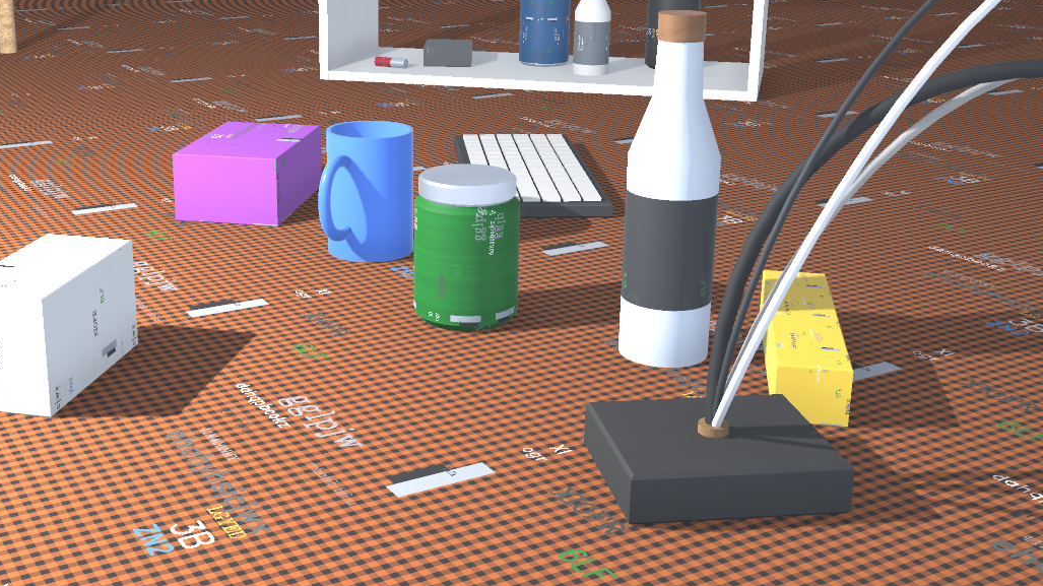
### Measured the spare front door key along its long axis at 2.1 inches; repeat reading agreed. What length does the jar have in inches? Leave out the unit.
4.7

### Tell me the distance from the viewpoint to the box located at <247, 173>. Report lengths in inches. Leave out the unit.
47.4

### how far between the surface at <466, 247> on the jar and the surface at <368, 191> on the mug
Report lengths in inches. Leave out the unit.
7.2

